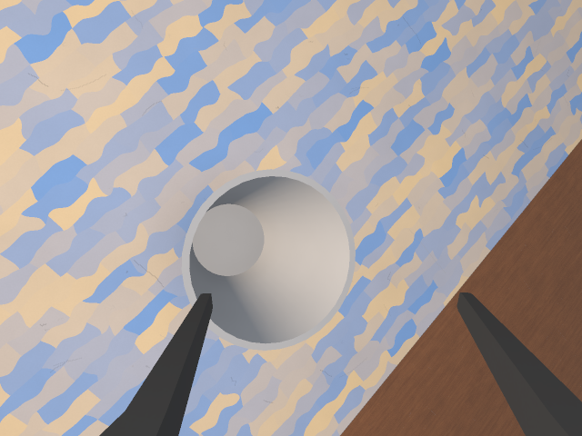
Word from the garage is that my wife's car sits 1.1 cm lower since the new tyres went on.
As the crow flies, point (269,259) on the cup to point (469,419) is 152.7 cm.
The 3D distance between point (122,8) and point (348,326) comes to 26.6 cm.
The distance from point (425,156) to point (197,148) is 18.3 cm.
